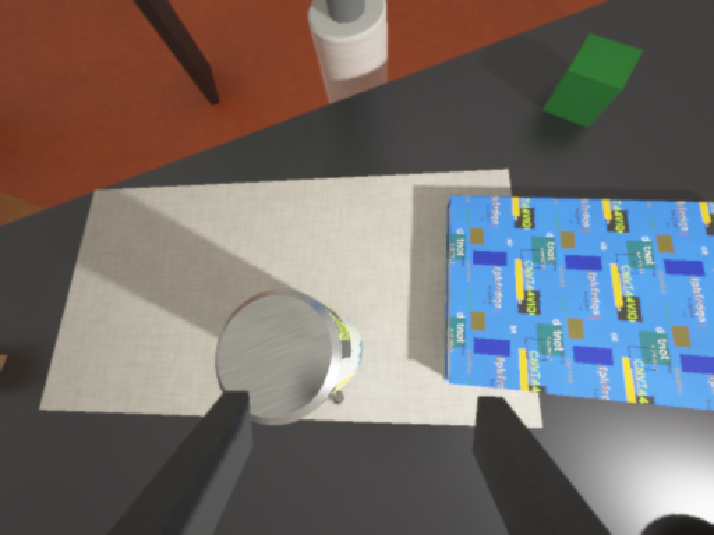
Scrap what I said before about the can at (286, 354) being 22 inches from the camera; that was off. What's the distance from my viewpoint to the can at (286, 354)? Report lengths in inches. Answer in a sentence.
The distance from the camera to the can at (286, 354) is 5.7 inches.
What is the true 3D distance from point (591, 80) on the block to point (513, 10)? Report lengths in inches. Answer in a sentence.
As the crow flies, point (591, 80) on the block to point (513, 10) is 71.1 inches.
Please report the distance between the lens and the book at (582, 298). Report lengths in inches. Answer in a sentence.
The depth at the book at (582, 298) is 9.1 inches.
